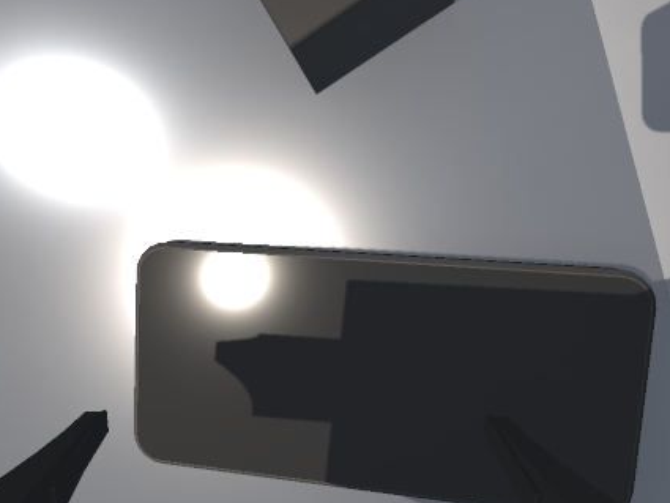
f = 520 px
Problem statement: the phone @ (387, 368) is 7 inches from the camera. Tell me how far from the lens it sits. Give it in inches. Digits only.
7

